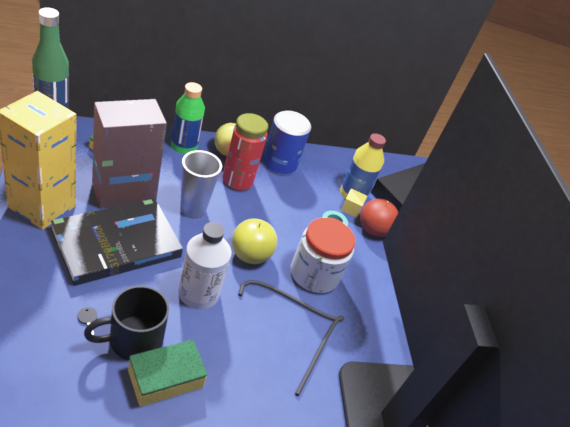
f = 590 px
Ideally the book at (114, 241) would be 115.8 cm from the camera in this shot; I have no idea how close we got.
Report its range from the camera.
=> 95 cm
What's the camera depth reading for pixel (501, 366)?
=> 64.3 cm
